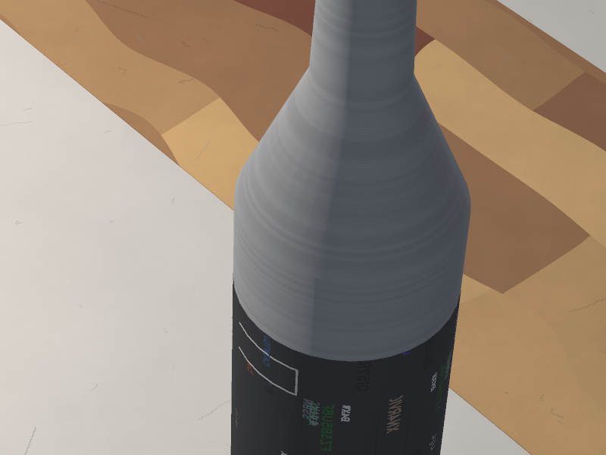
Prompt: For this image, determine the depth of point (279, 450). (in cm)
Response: 68.1

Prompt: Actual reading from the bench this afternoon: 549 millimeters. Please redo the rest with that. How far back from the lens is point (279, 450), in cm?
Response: 54.9

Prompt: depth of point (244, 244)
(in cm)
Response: 51.1

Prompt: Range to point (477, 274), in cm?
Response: 70.8

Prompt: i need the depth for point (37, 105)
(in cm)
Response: 76.5

